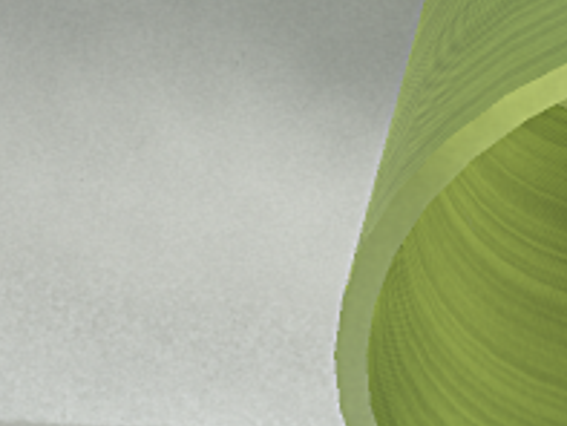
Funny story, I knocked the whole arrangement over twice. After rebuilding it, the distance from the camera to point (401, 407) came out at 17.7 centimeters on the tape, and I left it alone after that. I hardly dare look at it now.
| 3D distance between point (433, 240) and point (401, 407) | 3 centimeters |
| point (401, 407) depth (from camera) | 17.7 centimeters |
